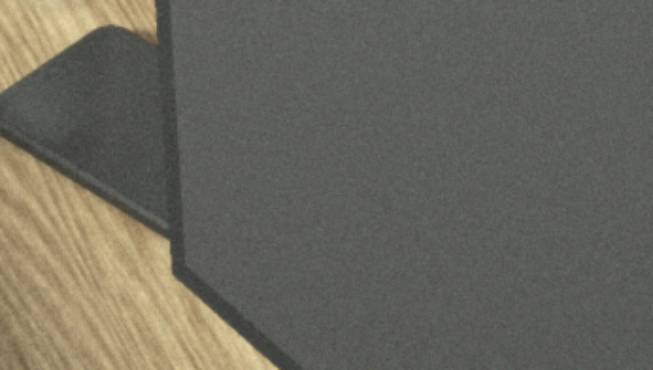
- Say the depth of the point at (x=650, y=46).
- around 1.34 m
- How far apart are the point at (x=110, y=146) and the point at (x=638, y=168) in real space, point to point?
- around 0.47 m
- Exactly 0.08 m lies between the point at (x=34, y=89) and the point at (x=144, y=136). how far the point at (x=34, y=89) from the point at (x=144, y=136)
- 0.08 m
